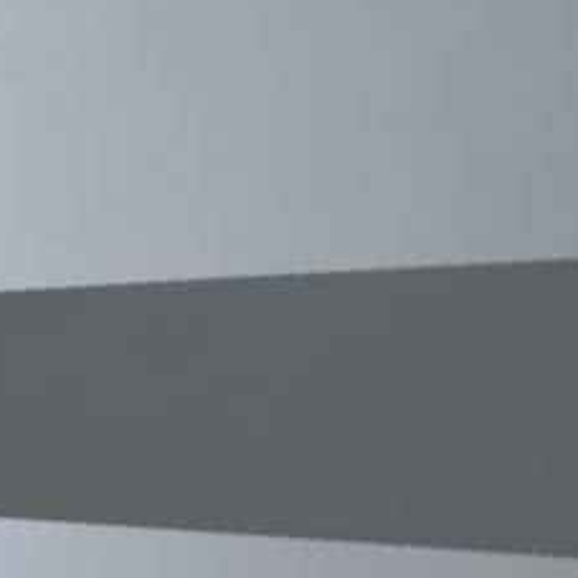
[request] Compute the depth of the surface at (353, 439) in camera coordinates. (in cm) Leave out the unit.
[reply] 30.9
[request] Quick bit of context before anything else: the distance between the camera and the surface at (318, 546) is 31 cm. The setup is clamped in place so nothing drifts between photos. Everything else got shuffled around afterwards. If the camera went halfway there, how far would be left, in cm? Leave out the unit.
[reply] 15.5
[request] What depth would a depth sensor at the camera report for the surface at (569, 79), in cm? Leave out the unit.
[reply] 29.7
